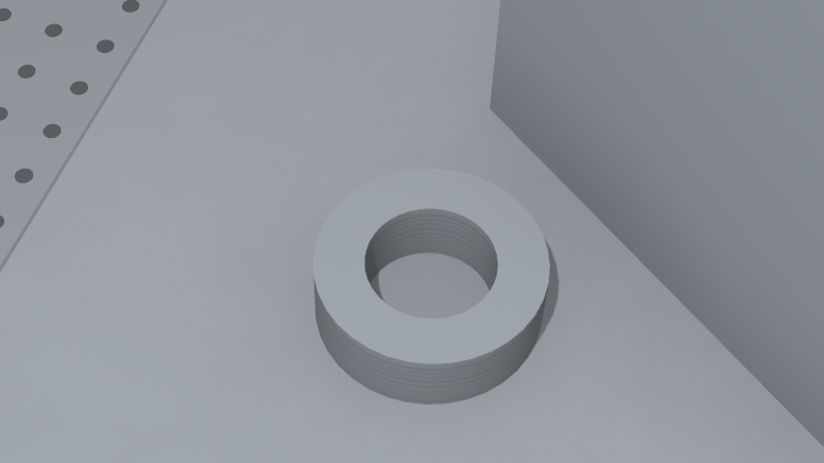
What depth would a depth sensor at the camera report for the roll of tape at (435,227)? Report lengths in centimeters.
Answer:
Maybe 40.9 cm.
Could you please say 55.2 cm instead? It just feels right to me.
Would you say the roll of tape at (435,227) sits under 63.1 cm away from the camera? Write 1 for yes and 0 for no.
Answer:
1
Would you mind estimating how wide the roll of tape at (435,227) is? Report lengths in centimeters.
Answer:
roughly 5.5 cm
